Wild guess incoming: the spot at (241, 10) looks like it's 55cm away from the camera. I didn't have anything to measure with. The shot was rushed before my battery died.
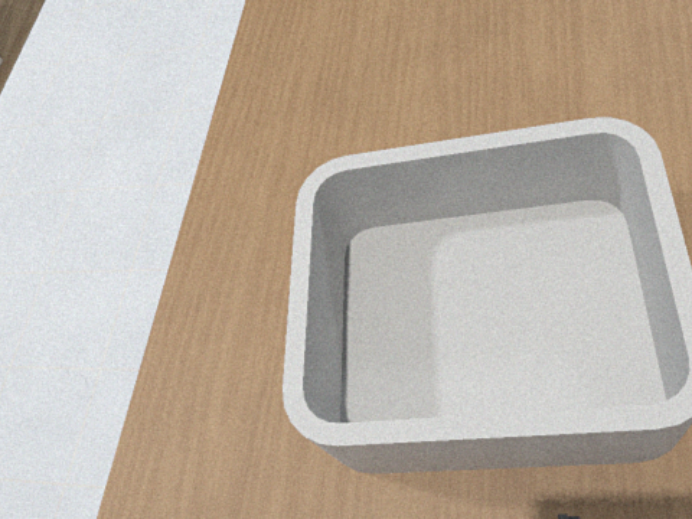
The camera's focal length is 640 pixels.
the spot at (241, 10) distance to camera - 41cm
